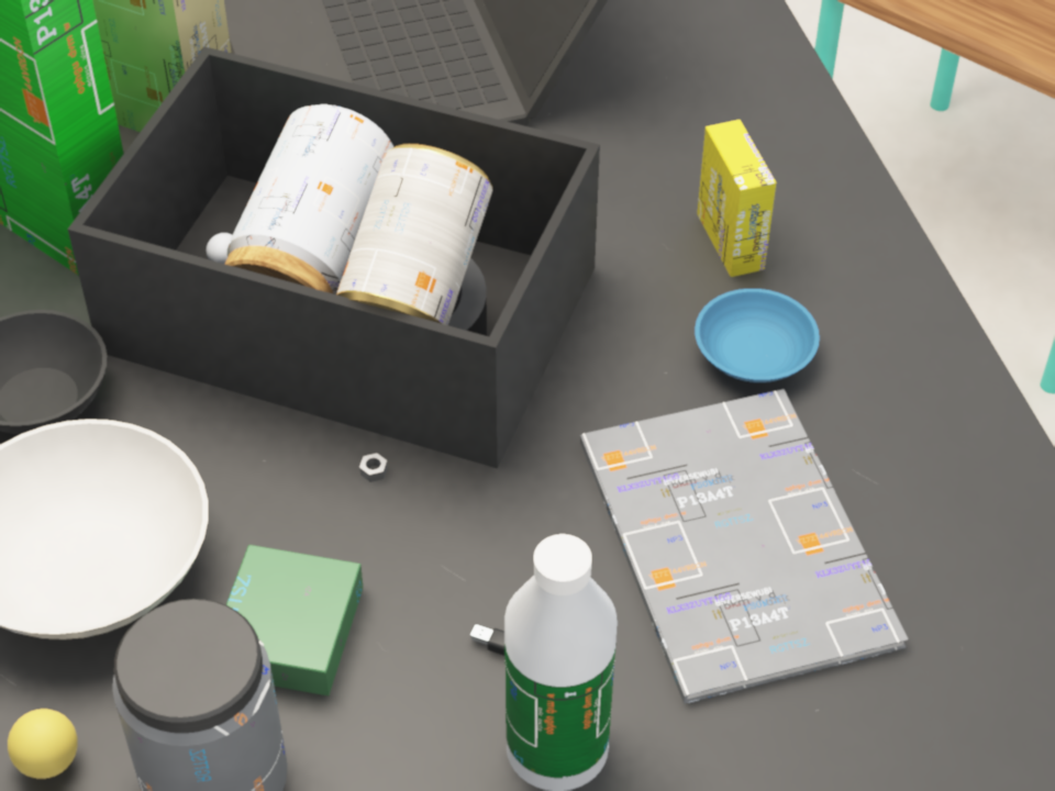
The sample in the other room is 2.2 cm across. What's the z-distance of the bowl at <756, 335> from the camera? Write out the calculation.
True span ≈ 8.5 cm
Opposite edges: (696, 335), (818, 335)
Span in pixels = 818 - 696 = 122 px
Focal length ≈ 1950 px
Depth = focal length · true span / span in pixels = 1950 · 8.5 / 122 = 135.9 cm
